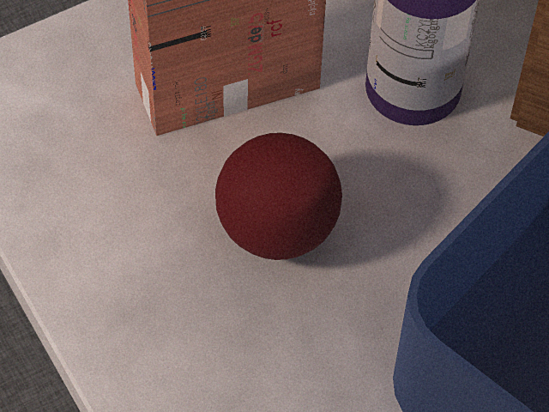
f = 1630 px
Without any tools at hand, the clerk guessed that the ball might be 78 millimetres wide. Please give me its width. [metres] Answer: Probably around 0.065 m.
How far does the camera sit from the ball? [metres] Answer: The depth is 0.825 m.
